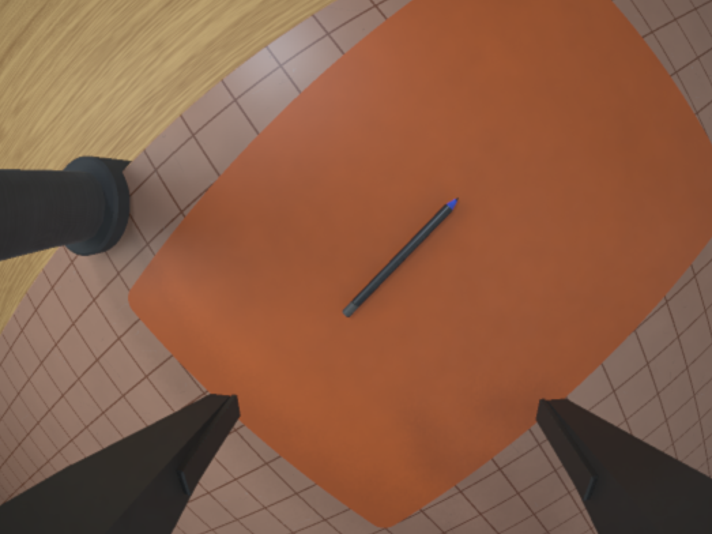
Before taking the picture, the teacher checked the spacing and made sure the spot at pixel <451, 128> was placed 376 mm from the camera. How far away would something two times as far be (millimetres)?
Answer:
752
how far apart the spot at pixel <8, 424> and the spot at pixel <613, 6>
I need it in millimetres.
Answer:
1165
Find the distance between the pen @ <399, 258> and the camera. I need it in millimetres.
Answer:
391
